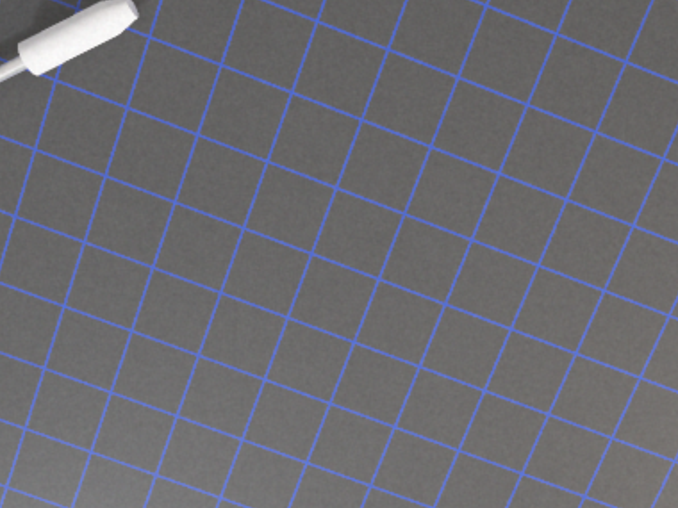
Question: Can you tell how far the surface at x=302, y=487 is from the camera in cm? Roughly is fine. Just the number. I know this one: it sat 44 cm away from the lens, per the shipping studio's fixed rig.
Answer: 44

